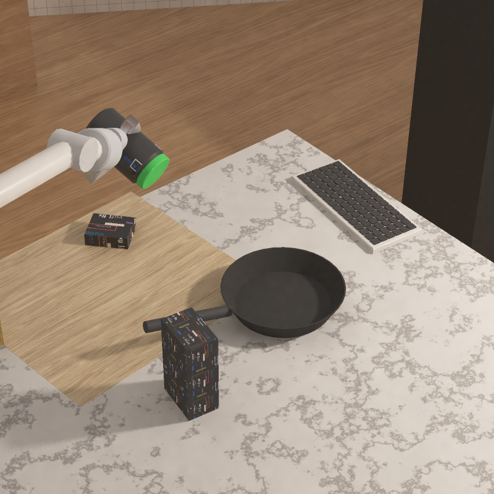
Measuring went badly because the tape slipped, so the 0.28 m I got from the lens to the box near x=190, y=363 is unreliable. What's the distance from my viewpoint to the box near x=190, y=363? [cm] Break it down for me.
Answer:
Real size ≈ 19.3 cm
Edges: (188, 308), (193, 418)
Size in pixels = sqrt((193 - 188)^2 + (418 - 308)^2) = 110 px
Focal length ≈ 1200 px
Distance = focal length * real size / size in pixels = 1200 * 19.3 / 110 = 210.5 cm
